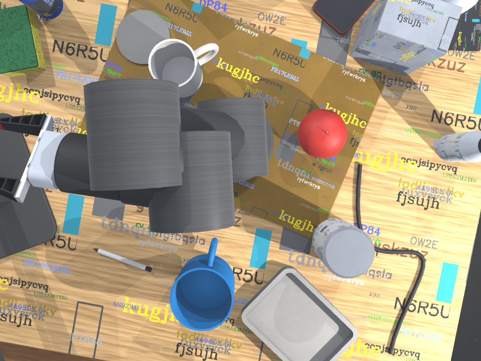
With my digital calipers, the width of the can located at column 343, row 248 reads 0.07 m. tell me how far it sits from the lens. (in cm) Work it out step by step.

Physical size = 7.0 cm (as stated)
Opposite edges: (325, 265), (361, 229)
Size in pixels = sqrt((361 - 325)^2 + (265 - 229)^2) = 51 px
Focal length ≈ 490 px
Depth = focal length * physical size / size in pixels = 490 * 7.0 / 51 = 67.3 cm
